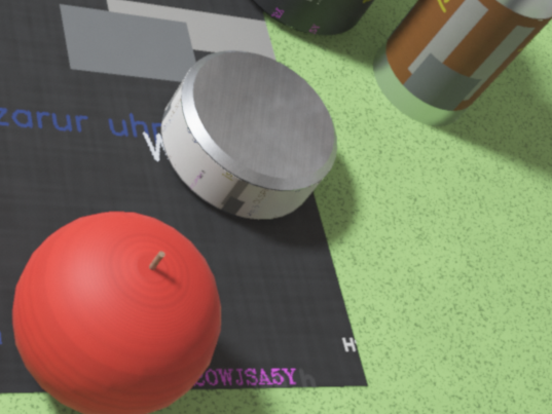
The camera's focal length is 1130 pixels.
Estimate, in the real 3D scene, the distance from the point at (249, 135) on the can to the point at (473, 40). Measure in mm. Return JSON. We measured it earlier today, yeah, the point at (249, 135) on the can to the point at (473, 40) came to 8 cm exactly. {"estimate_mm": 80}
